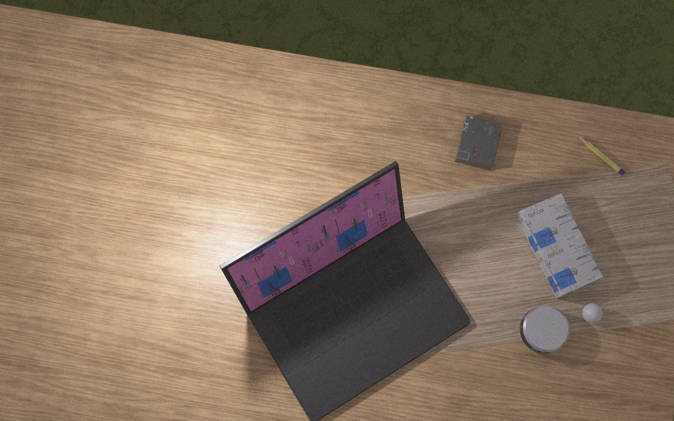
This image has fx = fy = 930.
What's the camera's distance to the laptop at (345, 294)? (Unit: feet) About 6 feet.
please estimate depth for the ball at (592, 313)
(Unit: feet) 6 feet from the camera.
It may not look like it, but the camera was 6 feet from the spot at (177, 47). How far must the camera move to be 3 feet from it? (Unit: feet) That comes to 3 feet.
